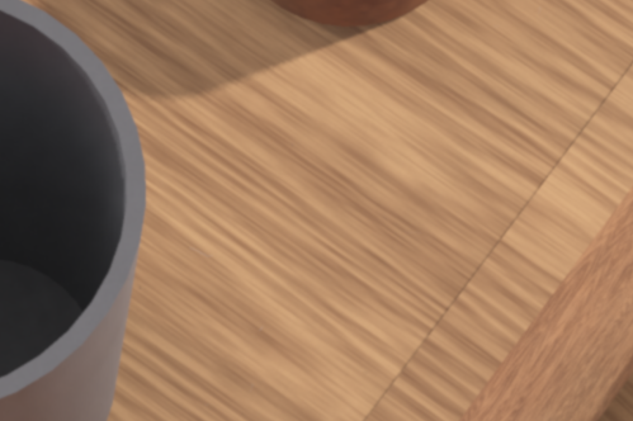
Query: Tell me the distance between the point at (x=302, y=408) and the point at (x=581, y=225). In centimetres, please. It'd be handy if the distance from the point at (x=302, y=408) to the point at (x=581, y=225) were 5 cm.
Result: 6.4 cm.
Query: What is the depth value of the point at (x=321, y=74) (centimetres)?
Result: 58.3 cm.
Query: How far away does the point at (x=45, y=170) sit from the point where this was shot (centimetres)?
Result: 51.9 cm.
